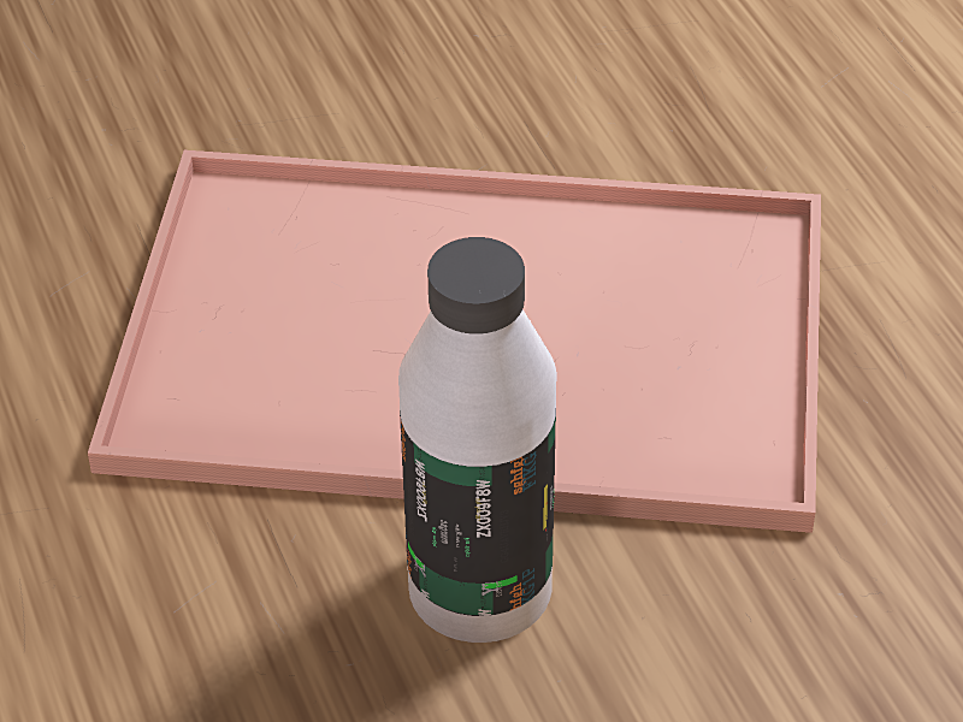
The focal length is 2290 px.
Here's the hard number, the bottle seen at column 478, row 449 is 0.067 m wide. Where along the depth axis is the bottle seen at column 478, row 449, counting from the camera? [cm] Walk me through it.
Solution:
Actual size = 6.7 cm (your figure)
Opposite edges: (401, 439), (554, 439)
Size in pixels = 554 - 401 = 153 px
Distance = focal length × actual size / size in pixels = 2290 × 6.7 / 153 = 100.3 cm
